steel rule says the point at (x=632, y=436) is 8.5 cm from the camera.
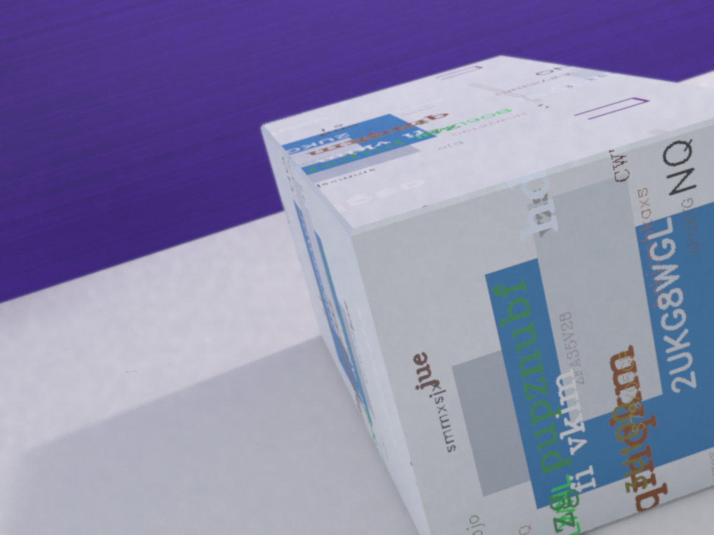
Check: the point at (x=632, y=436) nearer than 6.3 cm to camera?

Nope

